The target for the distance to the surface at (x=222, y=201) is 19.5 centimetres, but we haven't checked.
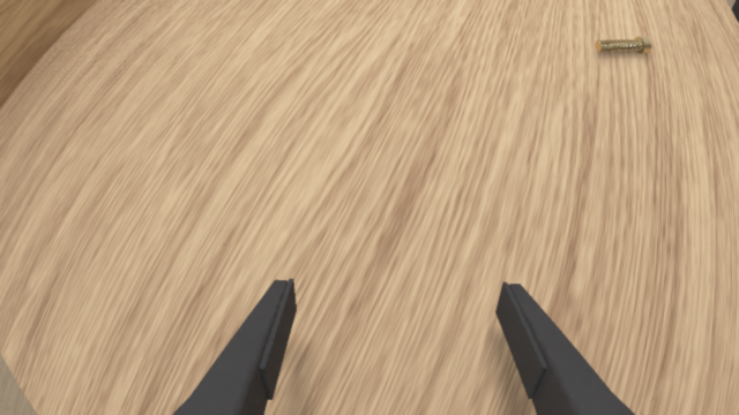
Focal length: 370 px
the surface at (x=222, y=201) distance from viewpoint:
18.9 centimetres
